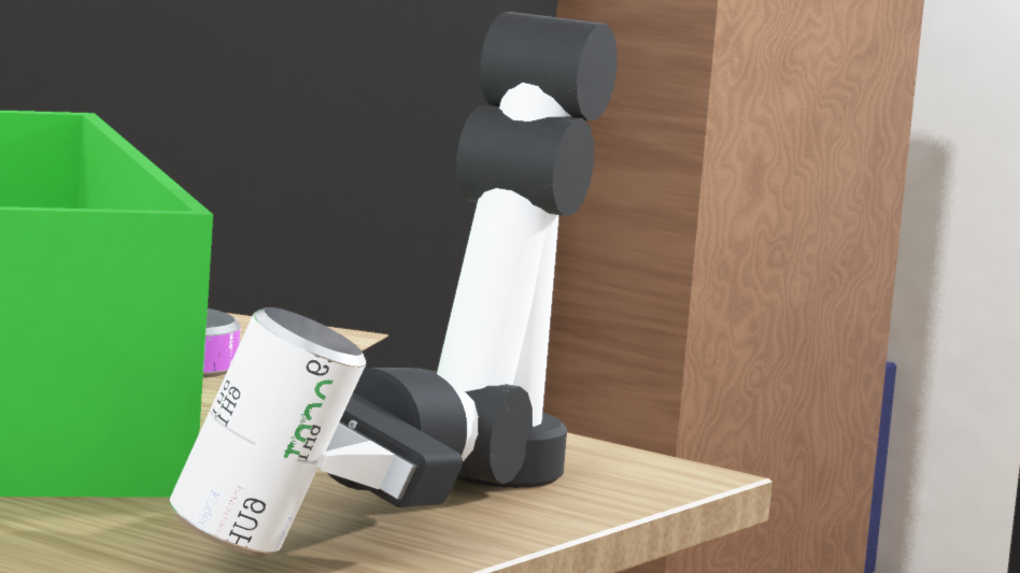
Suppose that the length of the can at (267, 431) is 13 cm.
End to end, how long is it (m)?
0.13 meters
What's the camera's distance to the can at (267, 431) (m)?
around 1.83 meters
